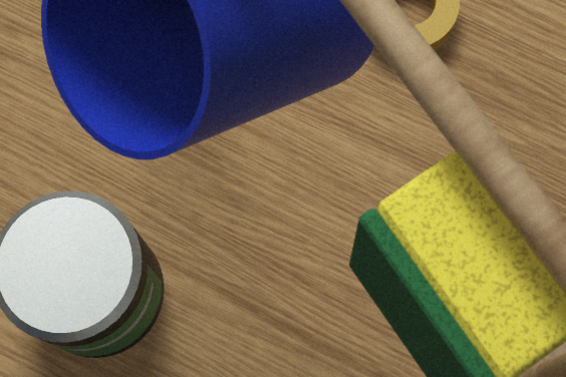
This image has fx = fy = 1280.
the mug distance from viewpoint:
17.2 inches
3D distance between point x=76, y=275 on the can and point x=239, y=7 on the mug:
9.4 inches
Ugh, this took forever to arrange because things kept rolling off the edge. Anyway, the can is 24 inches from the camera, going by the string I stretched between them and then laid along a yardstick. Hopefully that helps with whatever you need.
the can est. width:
2.8 inches
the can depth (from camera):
24 inches
